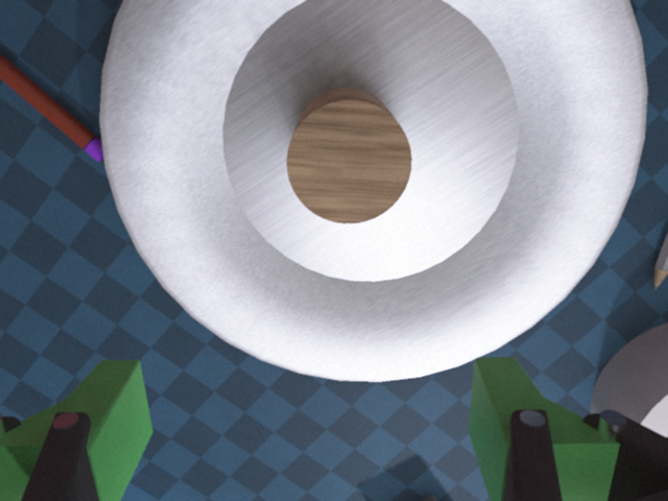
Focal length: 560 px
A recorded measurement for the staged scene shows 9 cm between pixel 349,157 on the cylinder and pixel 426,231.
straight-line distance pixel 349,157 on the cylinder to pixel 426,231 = 9 cm
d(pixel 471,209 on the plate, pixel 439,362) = 8.9 cm
